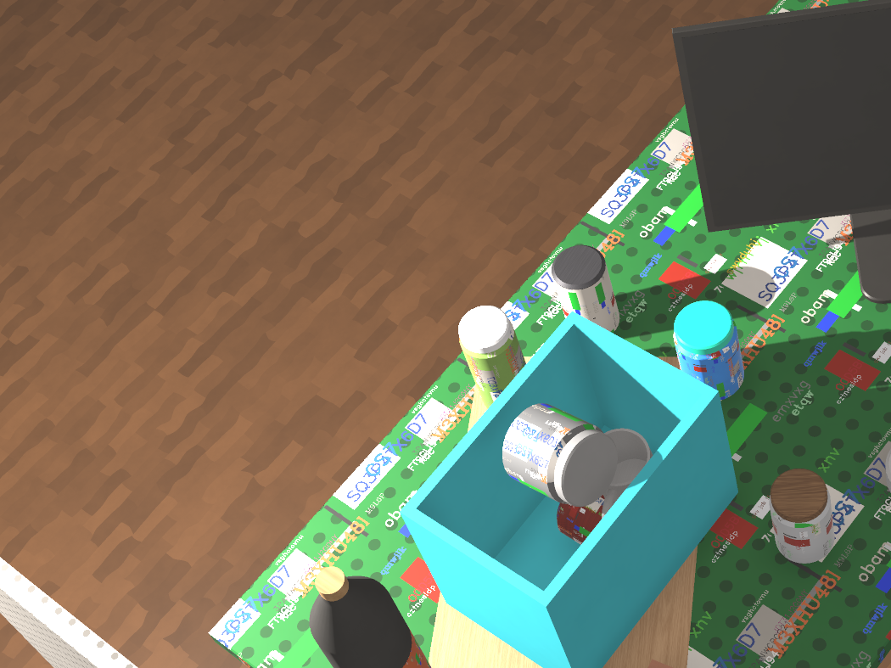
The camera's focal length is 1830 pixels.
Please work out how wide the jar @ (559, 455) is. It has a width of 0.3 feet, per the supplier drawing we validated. According to the information above, 0.3 feet.
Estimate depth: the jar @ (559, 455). The camera is 6.6 feet from the jar @ (559, 455).
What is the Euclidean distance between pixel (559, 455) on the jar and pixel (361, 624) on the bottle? Straight line: 0.9 feet.
